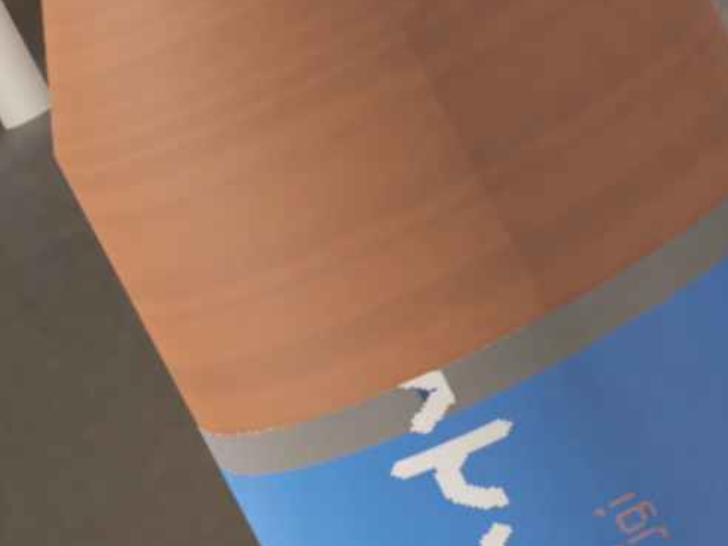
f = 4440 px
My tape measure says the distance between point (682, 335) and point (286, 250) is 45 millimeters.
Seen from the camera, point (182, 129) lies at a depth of 489 millimeters.
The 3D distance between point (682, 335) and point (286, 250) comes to 45 millimeters.
